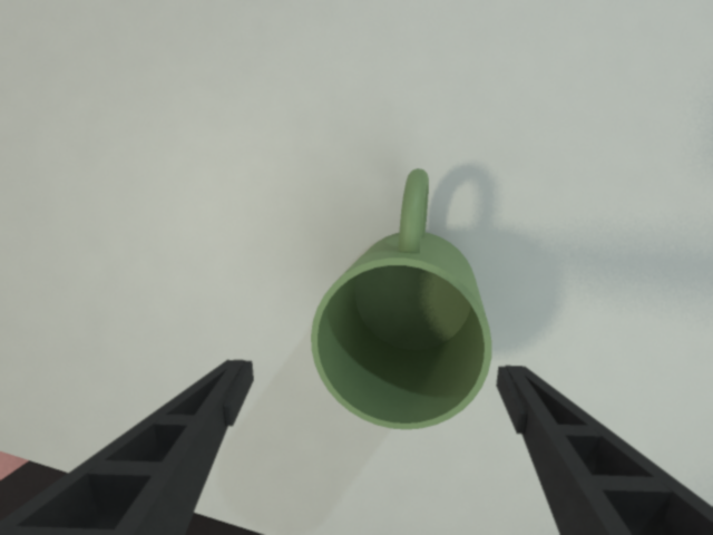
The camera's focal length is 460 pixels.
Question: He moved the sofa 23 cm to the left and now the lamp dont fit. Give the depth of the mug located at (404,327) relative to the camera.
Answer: About 29 cm

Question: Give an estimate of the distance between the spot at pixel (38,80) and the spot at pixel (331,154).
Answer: About 21 cm

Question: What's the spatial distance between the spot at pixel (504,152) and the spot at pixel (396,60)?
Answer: About 8 cm

